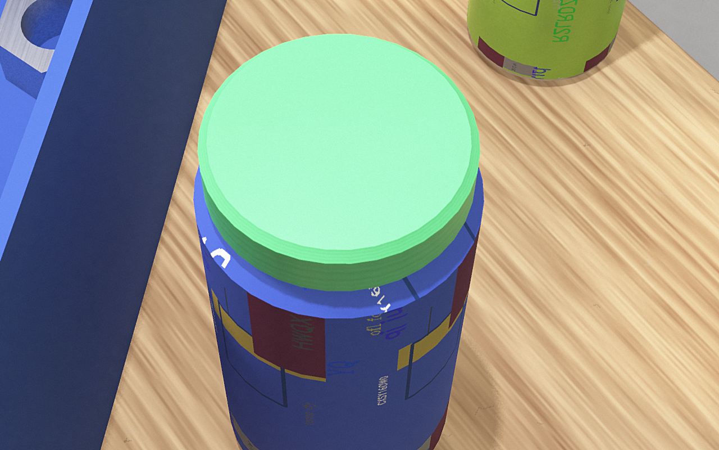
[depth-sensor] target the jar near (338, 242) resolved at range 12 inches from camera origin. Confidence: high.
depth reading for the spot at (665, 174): 20.3 inches
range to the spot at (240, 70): 13.1 inches
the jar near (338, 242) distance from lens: 12 inches
